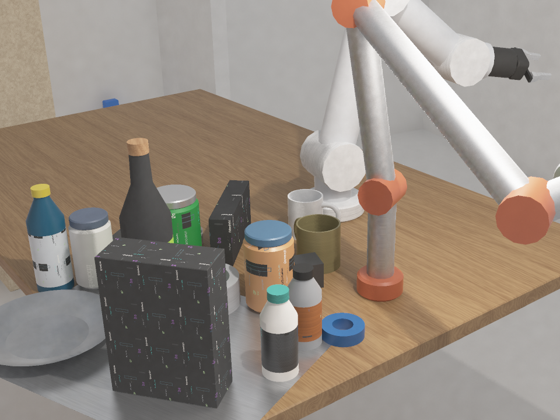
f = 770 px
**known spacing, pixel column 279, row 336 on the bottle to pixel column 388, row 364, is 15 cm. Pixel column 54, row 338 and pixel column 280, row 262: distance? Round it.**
30 cm

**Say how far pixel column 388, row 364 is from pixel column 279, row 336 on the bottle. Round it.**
It comes to 15 cm.

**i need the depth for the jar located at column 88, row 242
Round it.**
Depth: 104 cm.

